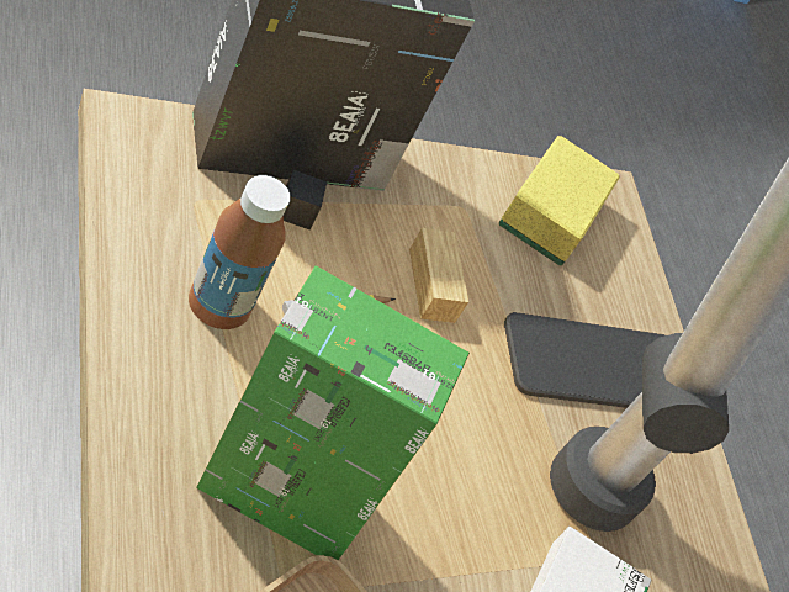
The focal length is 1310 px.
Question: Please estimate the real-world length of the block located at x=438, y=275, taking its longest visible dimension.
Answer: Around 7cm.

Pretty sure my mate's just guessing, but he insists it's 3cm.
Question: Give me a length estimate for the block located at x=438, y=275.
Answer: Around 7cm.

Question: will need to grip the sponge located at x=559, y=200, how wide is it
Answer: Around 6cm.

